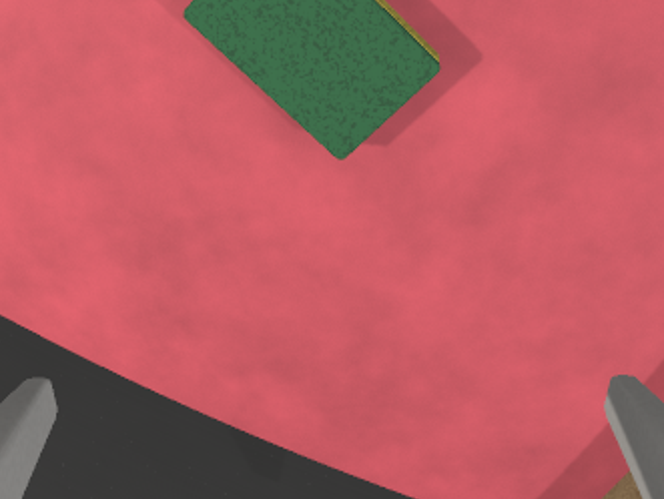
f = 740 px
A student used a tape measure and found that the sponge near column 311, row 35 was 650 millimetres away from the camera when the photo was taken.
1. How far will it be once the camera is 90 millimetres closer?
560 millimetres
